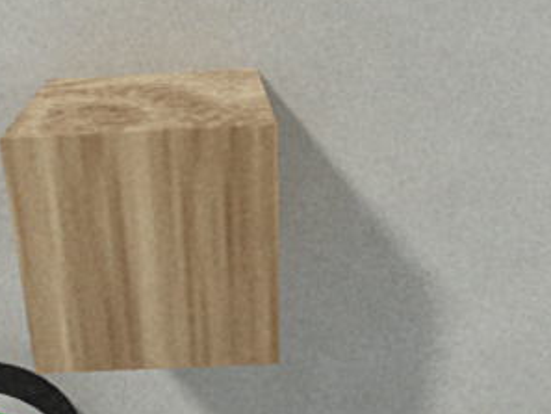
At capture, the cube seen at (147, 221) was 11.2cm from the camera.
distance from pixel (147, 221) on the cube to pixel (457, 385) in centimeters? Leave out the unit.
9.4
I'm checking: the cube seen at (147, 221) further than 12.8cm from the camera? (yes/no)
no
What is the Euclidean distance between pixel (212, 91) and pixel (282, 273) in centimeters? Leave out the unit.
4.8
